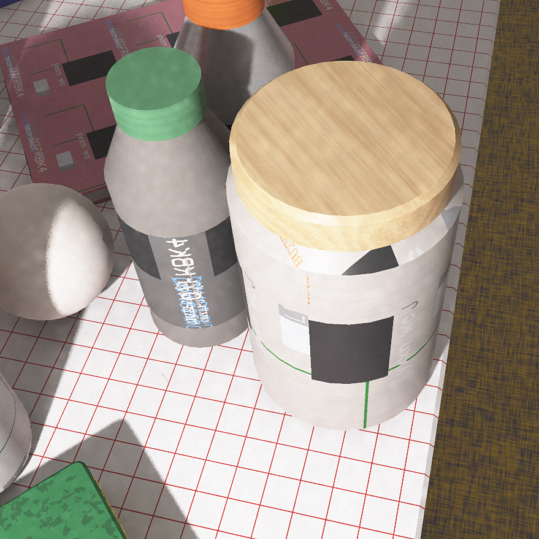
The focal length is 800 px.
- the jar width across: 67 millimetres.
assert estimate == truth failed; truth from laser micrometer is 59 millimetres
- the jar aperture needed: 59 millimetres.
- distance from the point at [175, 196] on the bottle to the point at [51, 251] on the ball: 63 millimetres.
